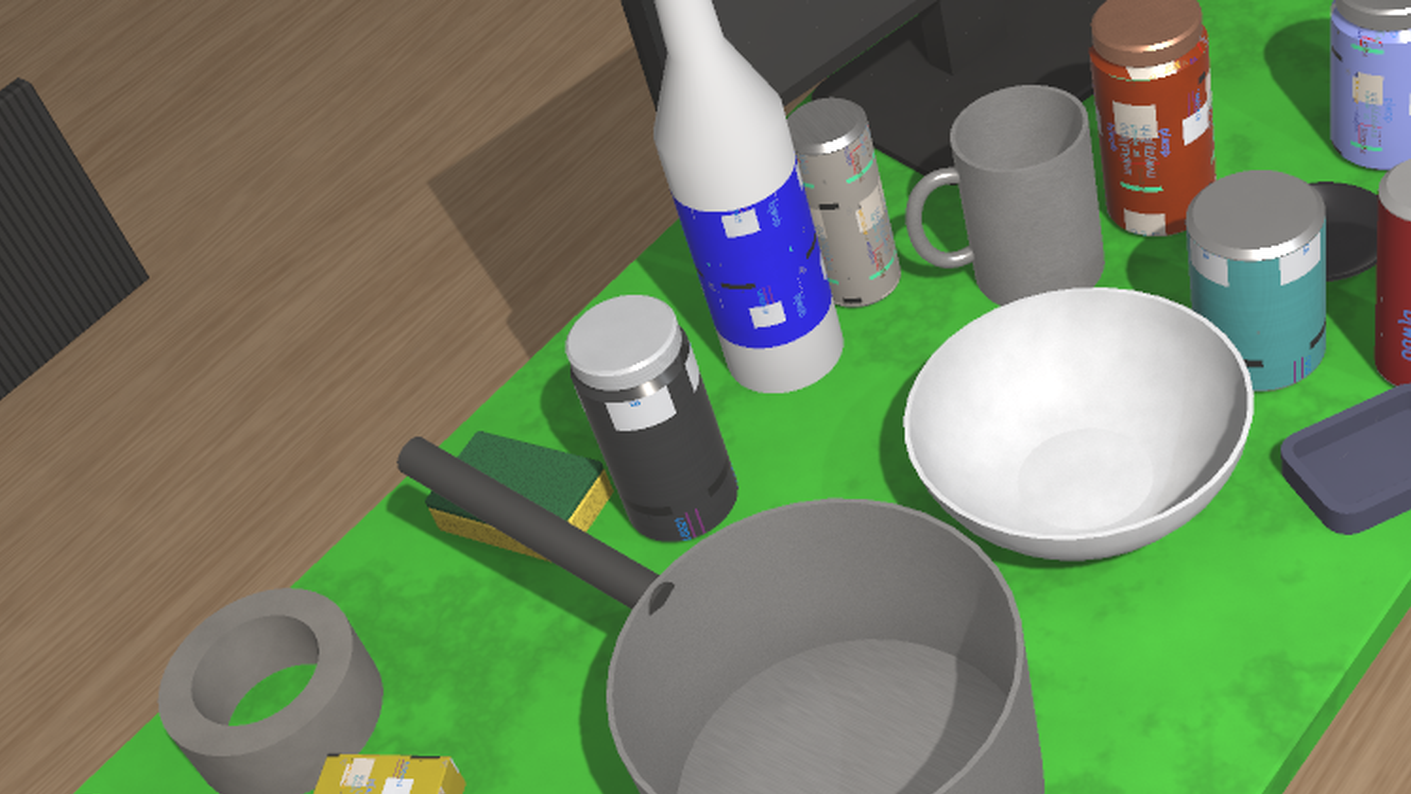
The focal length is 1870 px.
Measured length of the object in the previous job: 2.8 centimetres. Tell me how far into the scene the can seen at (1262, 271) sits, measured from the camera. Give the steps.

Physical size ≈ 12.5 cm
Edge pixels: (1256, 171), (1256, 390)
Size in the image = 390 - 171 = 219 px
Depth = focal length · physical size / size in the image = 1870 · 12.5 / 219 = 106.7 cm
